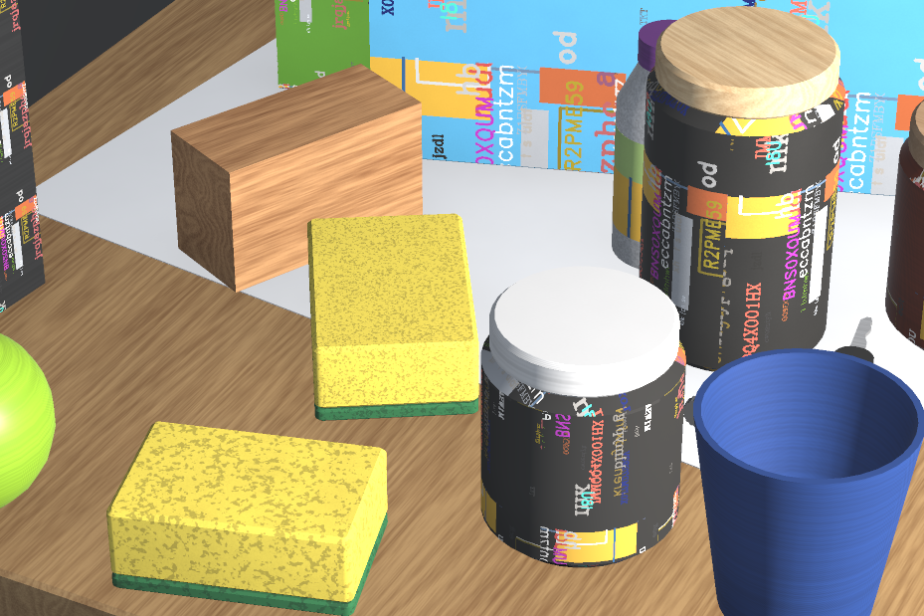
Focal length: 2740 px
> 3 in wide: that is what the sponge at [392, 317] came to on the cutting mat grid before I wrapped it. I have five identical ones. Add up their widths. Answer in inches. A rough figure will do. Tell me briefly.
That would be 15 in.
